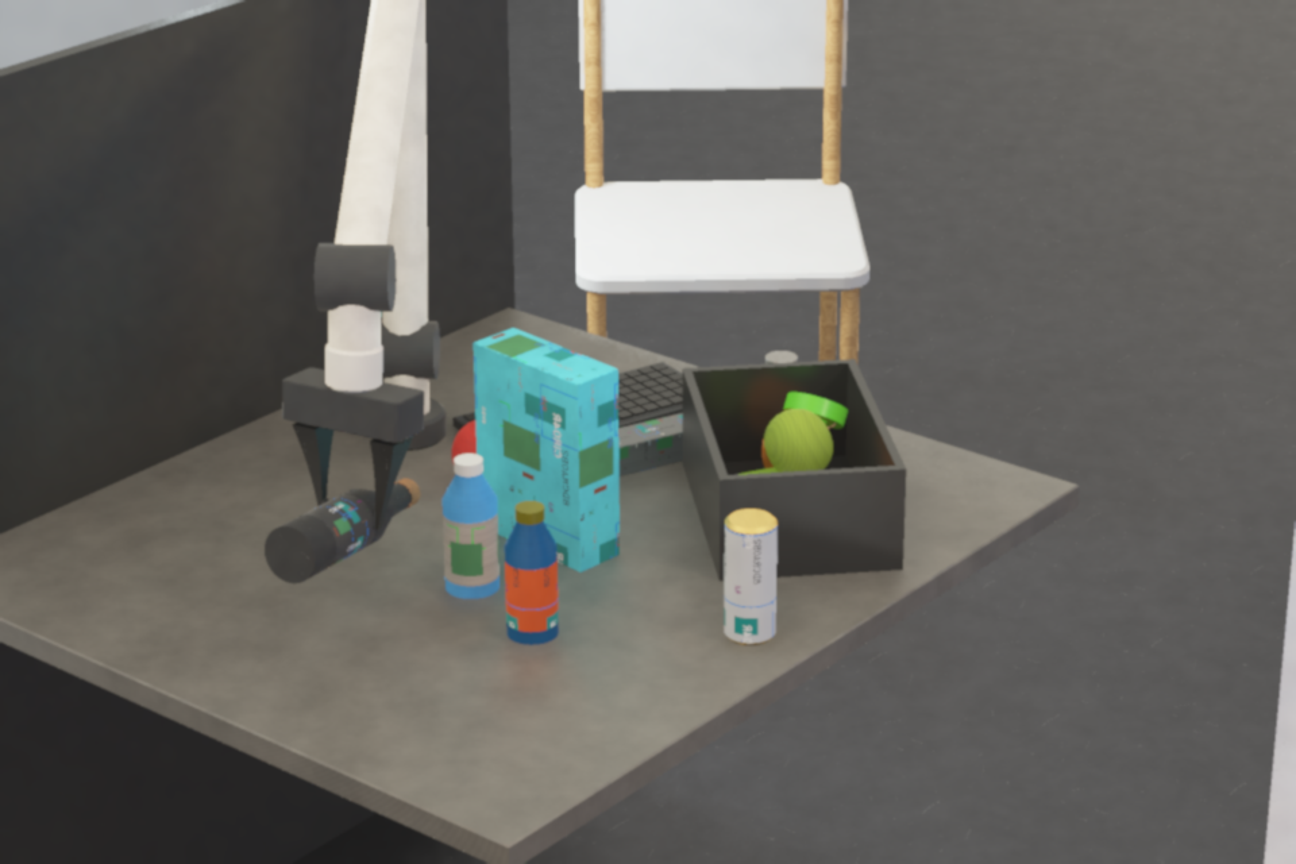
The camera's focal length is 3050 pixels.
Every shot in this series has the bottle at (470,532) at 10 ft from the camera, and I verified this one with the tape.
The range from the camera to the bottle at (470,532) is 10 ft.
